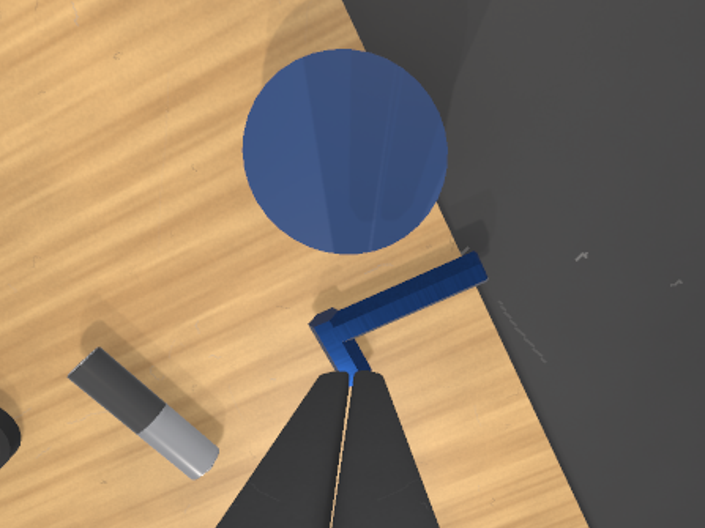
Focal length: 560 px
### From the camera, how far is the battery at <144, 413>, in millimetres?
153 mm.

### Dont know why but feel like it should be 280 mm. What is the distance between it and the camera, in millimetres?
153 mm.

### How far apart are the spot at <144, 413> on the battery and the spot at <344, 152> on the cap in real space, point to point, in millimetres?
89 mm.

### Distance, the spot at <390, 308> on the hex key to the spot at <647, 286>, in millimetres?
70 mm.

